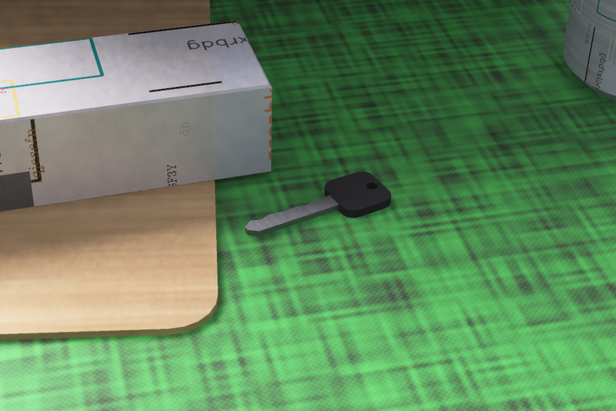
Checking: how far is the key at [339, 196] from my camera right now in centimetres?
43.4 cm
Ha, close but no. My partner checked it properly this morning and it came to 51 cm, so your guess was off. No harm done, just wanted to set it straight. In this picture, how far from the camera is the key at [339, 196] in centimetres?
51 cm
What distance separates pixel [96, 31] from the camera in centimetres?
61.3 cm
